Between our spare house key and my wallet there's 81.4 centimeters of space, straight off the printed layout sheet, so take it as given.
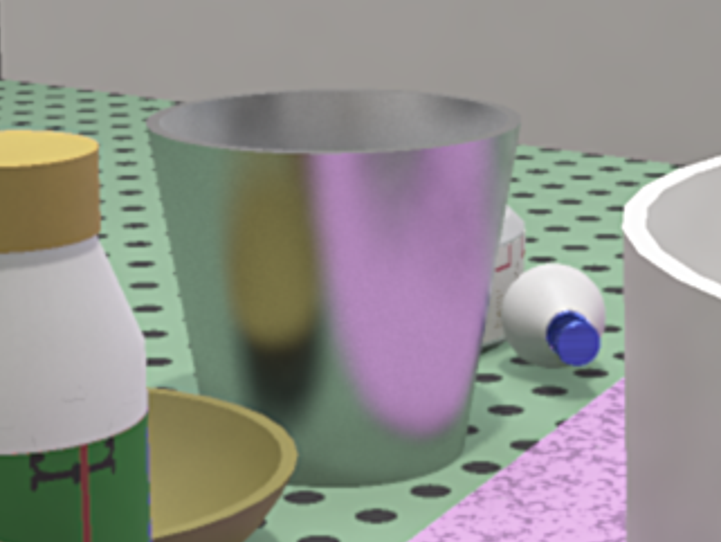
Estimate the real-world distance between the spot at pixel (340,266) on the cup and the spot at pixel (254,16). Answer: 351.4 centimeters
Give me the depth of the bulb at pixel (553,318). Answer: 56.5 centimeters
